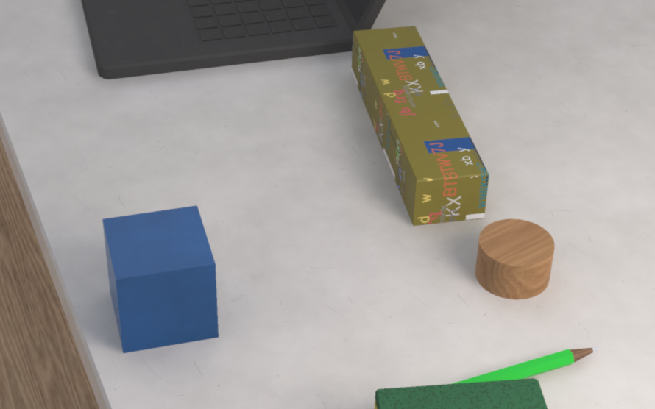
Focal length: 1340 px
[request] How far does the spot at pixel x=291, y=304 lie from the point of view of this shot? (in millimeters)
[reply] About 830 mm.
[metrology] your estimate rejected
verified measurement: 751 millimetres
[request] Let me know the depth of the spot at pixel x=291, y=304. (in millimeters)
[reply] 751 mm.
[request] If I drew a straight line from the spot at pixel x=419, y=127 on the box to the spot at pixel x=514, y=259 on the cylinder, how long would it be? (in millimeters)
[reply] About 126 mm.
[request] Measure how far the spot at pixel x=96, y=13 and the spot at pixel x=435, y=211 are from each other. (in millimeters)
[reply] About 330 mm.
